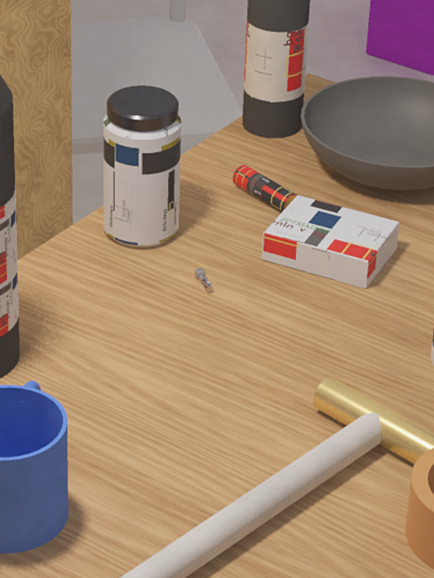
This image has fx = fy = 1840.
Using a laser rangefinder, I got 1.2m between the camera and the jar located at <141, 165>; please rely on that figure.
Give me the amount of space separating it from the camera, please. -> 1.2m
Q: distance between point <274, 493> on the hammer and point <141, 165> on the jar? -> approx. 0.29m
